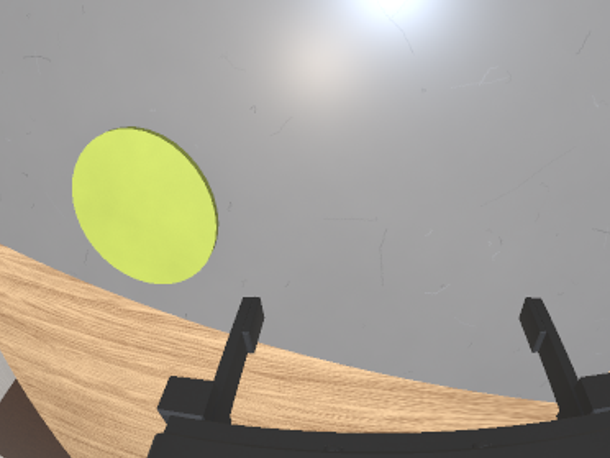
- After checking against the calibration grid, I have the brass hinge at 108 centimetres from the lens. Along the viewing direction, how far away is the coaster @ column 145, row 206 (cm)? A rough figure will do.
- 21 centimetres.
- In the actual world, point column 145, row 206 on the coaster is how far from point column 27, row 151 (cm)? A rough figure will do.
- 10 centimetres.
